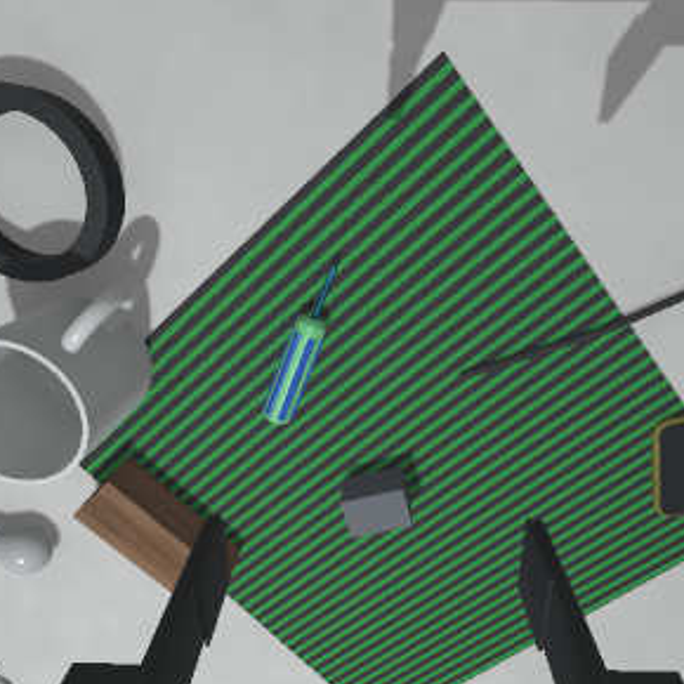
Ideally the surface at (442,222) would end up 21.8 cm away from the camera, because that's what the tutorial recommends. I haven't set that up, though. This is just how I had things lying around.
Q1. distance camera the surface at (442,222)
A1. 36.4 cm

